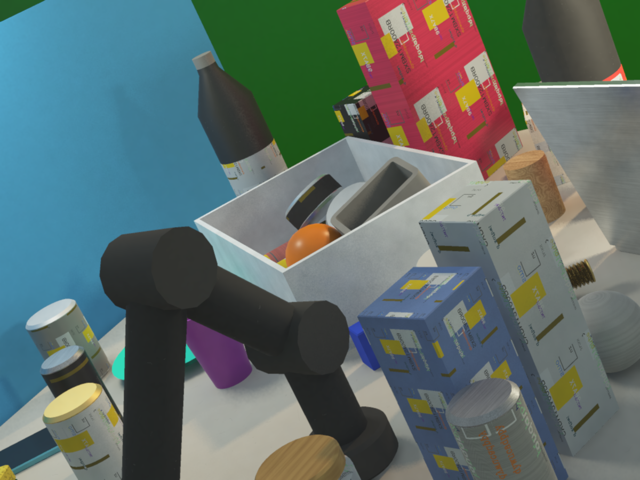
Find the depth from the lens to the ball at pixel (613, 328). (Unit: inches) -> about 34.8 in
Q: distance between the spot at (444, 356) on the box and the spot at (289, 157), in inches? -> about 124.4 in
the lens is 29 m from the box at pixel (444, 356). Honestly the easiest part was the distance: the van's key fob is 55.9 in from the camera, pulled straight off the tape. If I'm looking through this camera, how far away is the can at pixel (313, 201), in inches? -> about 55.5 in
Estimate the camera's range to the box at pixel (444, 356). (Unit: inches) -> About 28.8 in, going by the photo. Is 29 m a typo?
